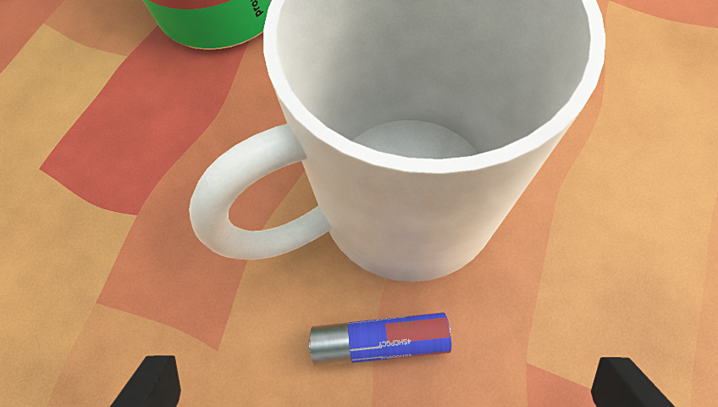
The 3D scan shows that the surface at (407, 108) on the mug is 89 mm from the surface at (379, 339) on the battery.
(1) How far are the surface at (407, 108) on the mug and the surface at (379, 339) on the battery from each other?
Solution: 89 mm
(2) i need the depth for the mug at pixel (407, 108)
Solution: 173 mm
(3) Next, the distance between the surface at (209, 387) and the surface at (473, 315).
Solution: 94 mm
